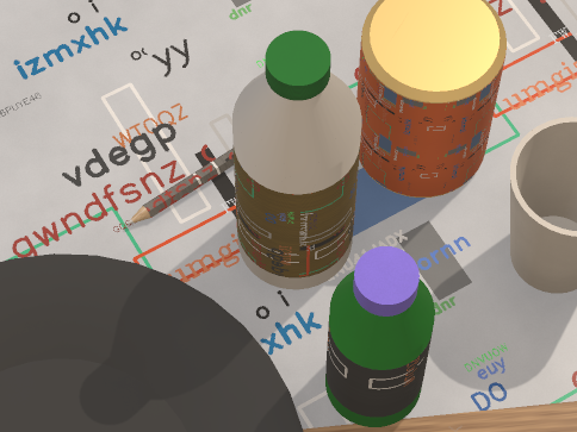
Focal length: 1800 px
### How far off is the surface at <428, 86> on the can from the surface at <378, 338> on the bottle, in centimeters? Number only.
13.7

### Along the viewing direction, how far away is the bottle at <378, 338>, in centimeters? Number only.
84.3

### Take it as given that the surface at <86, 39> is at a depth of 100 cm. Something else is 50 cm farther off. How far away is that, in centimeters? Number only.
150

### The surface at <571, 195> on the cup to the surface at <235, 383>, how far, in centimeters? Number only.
20

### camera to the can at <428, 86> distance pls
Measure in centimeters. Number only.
86.3

